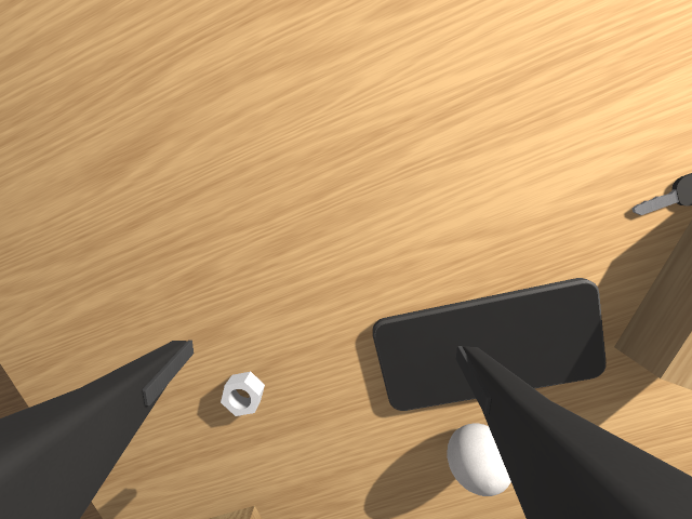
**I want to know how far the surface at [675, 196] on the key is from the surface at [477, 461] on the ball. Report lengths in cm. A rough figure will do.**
20 cm

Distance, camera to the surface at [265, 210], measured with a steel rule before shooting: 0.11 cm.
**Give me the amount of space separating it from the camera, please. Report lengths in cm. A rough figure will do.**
That 0.11 cm doesn't fit this picture. I'd estimate 23 cm.

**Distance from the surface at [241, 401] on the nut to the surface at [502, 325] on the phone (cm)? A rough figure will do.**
19 cm

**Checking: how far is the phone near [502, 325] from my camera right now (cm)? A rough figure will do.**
22 cm

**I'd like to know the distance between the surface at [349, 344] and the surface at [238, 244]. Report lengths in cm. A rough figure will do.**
10 cm

